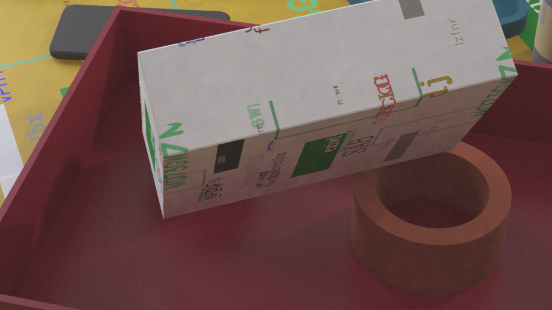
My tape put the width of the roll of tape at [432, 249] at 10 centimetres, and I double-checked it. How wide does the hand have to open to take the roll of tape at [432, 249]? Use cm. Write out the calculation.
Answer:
True size = 10.0 cm, as given
No estimate is needed, so the answer is 10.0 cm.
